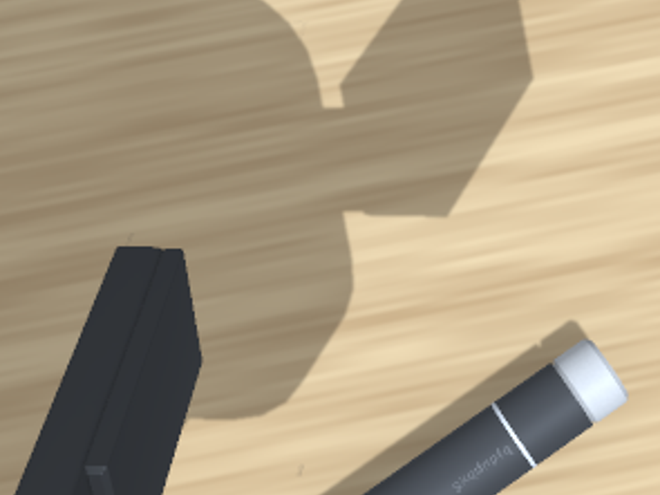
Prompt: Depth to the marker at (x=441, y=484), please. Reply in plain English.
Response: That's 276 mm.

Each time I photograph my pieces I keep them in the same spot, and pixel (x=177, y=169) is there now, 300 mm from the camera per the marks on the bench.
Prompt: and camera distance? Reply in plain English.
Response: The depth is 300 mm.

